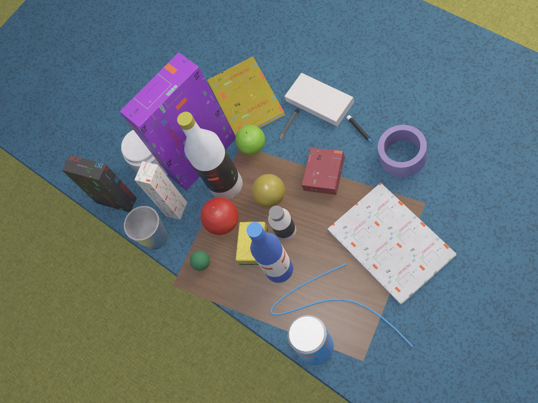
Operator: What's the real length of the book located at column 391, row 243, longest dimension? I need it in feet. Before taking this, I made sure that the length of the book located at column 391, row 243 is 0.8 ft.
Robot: Based on your figure, 0.8 ft.
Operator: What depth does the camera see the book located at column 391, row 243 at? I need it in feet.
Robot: That's 5.7 ft.
